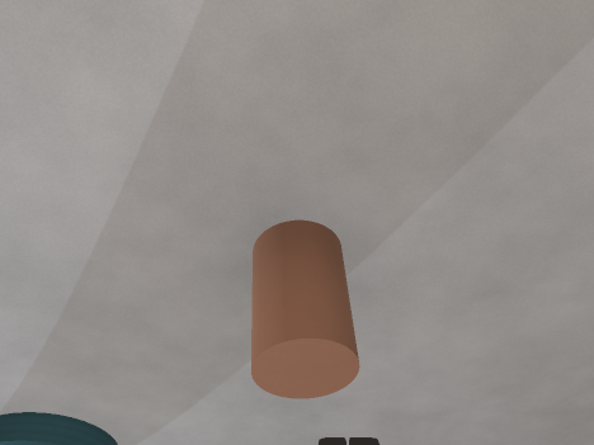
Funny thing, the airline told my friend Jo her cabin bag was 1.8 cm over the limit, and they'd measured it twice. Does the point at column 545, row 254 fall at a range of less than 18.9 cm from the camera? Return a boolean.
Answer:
False
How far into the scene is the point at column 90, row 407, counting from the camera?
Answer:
Close to 31.6 cm.
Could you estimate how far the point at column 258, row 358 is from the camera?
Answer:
Approximately 18.9 cm.
